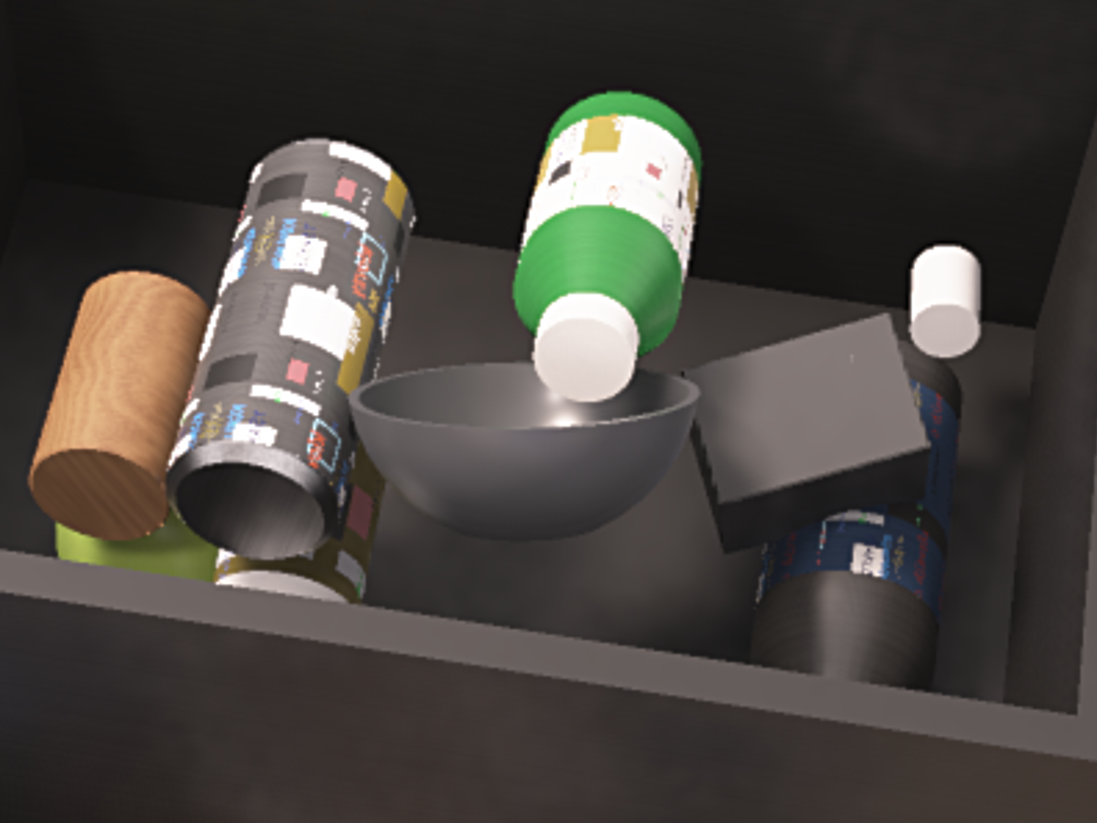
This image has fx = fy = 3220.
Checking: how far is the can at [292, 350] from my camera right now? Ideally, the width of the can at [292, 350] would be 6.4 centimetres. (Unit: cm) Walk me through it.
Actual span ≈ 5.2 cm
Edges: (208, 328), (375, 370)
Apparent span = √((375 − 208)² + (370 − 328)²) = 172 px
Distance = focal length × actual span ÷ apparent span = 3220 × 5.2 ÷ 172 = 97.3 cm
